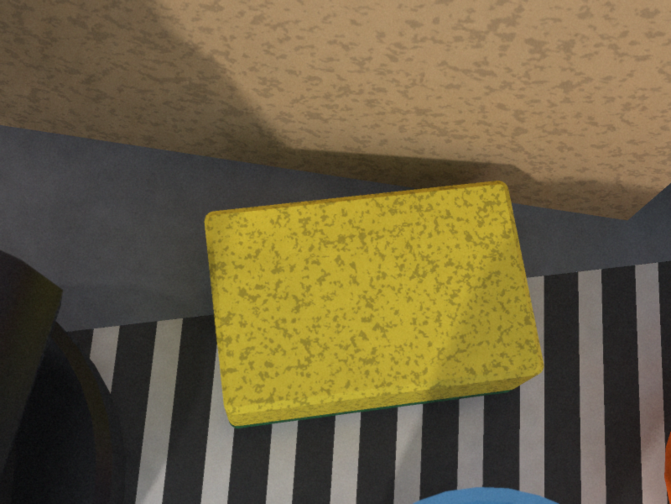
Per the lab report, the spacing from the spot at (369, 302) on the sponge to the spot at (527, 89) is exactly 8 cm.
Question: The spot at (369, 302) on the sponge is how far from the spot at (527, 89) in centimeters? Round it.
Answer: 8

